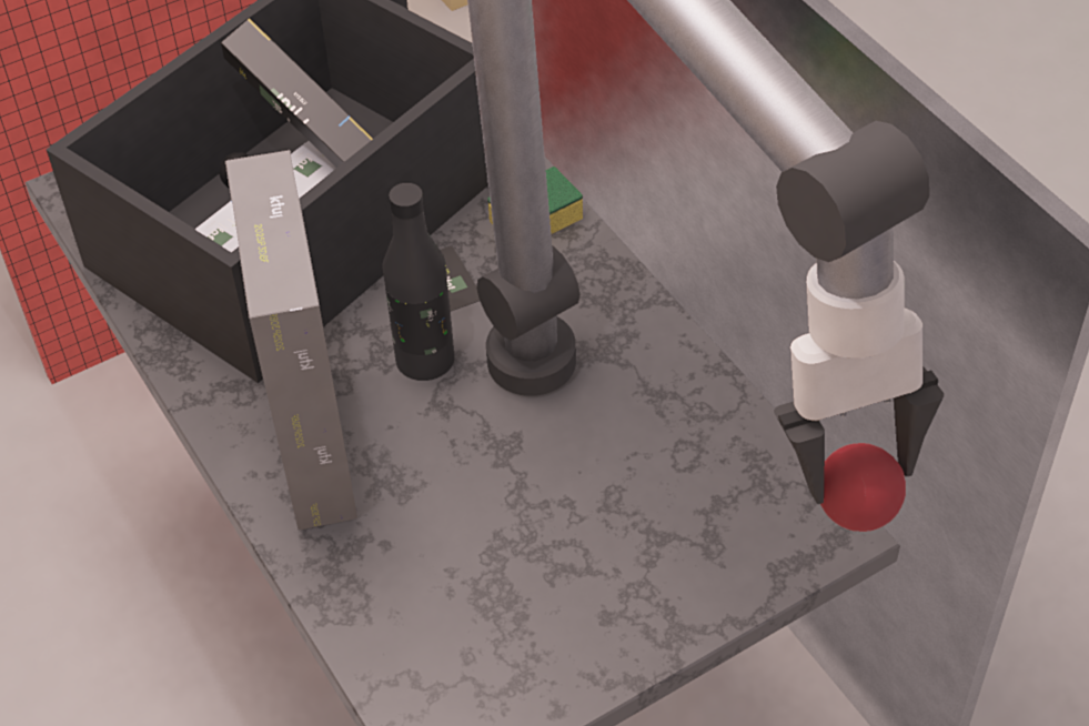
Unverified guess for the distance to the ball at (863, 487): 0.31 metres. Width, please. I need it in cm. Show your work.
Depth ≈ 131.5 cm
Edges: (824, 483), (904, 491)
Apparent size = √((904 - 824)² + (491 - 483)²) = 80 px
Focal length ≈ 1770 px
Actual size = depth · apparent size / focal length = 131.5 · 80 / 1770 = 5.9 cm
